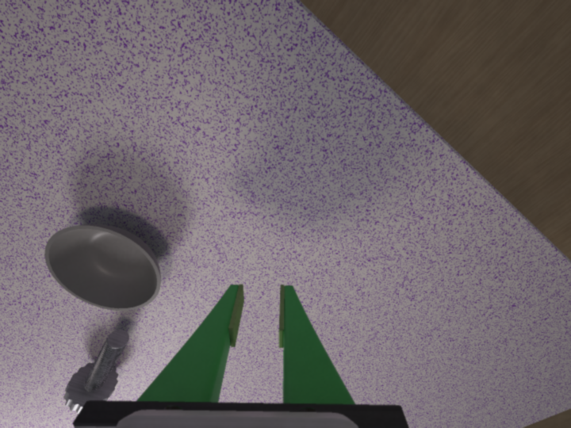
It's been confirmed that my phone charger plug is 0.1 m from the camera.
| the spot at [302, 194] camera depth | 0.198 m. |
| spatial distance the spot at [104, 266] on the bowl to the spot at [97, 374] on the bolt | 0.128 m. |
